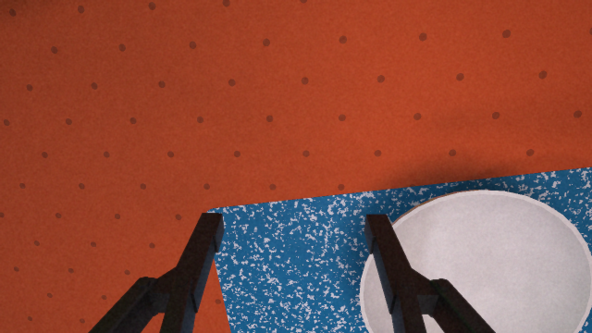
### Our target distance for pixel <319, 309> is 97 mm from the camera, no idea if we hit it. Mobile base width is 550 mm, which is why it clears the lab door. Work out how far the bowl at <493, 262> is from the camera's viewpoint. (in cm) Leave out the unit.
27.2

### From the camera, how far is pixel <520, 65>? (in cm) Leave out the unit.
23.6

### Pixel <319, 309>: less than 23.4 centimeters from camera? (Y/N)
N

